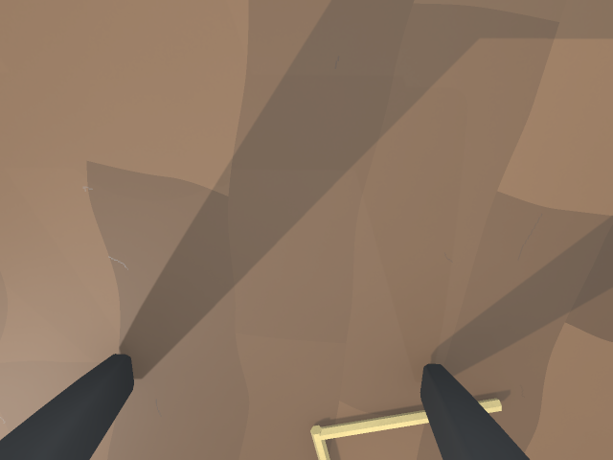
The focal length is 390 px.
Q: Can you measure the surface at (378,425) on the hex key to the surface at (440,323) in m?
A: 0.046m
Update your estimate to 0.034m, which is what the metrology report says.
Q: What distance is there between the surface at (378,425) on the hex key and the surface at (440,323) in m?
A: 0.034m
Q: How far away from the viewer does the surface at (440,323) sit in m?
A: 0.099m
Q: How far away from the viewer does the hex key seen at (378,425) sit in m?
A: 0.107m
